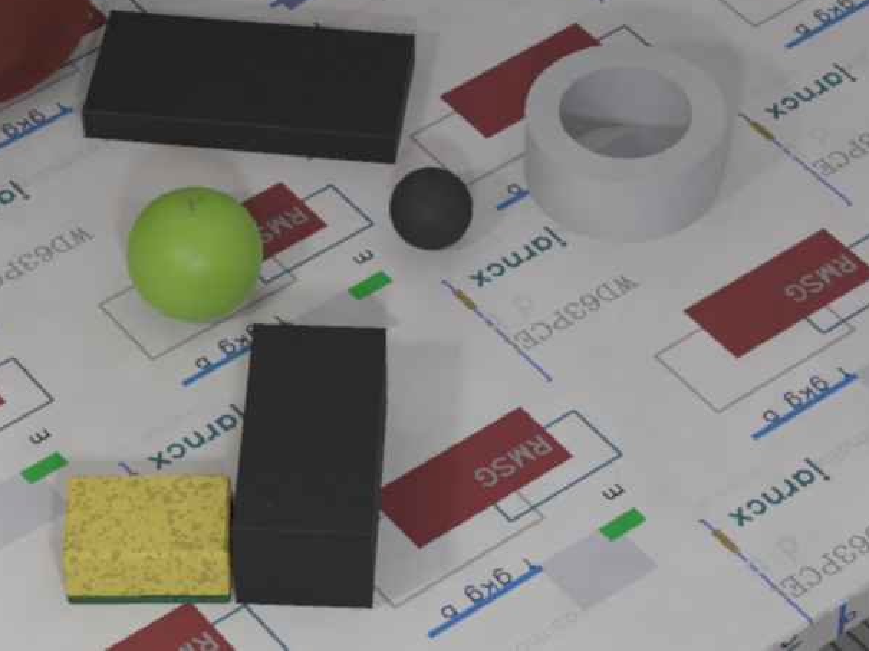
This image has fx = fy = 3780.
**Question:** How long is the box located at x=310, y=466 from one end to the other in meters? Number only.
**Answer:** 0.15

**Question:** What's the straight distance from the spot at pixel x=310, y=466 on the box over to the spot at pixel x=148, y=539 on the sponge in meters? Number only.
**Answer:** 0.09

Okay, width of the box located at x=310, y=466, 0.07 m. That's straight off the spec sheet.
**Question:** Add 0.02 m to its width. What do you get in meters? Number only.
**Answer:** 0.09

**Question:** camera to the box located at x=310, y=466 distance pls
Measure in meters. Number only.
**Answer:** 1.86

